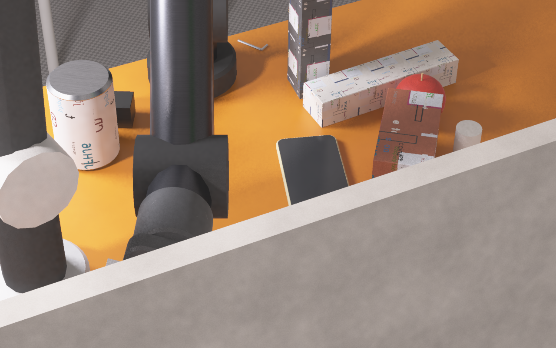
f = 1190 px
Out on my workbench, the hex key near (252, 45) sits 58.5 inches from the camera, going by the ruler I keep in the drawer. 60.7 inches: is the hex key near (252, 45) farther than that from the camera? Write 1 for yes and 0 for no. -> 0
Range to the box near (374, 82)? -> roughly 54.2 inches
